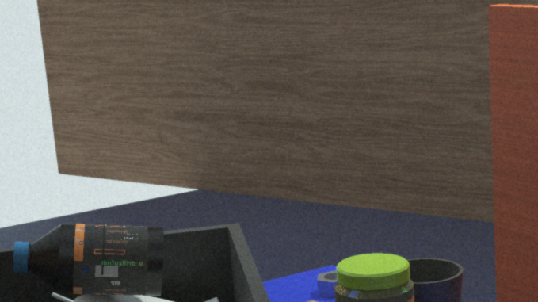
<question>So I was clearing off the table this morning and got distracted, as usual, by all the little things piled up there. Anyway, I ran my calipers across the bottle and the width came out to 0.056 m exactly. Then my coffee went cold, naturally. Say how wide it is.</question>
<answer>0.056 m</answer>
